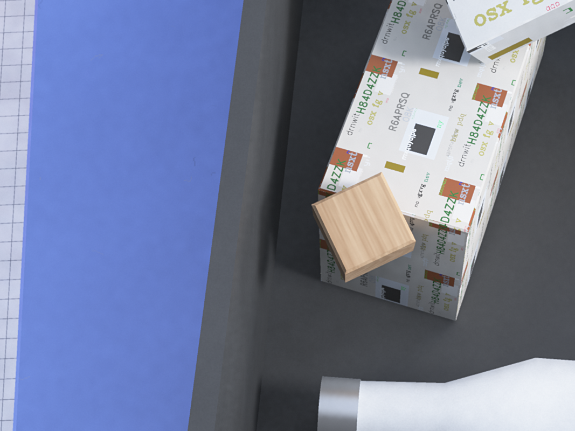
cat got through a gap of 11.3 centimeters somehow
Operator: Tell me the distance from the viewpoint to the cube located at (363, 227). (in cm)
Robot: around 66.8 centimeters
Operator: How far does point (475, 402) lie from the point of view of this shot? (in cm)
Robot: around 69.7 centimeters
